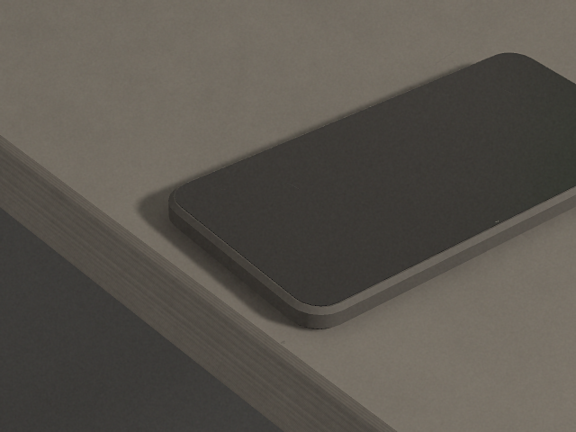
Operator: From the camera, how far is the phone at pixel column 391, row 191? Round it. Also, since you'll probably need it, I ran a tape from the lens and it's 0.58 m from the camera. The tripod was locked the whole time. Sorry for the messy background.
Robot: 0.58 m
